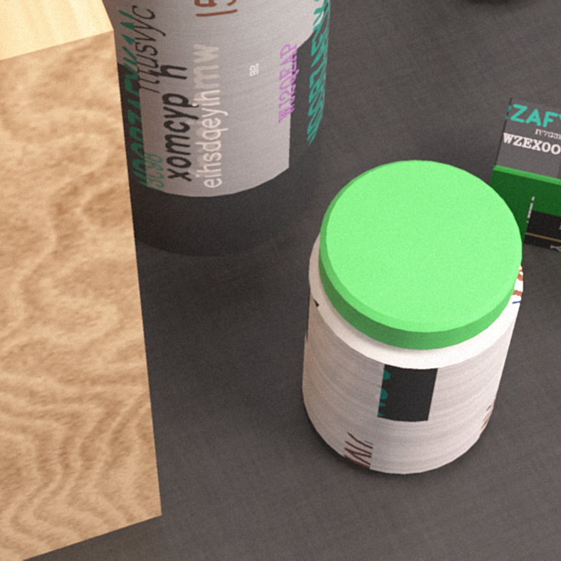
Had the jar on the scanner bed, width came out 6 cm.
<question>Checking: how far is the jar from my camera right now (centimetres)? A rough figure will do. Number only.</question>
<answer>50</answer>
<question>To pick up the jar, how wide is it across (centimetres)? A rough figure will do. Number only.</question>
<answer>6</answer>
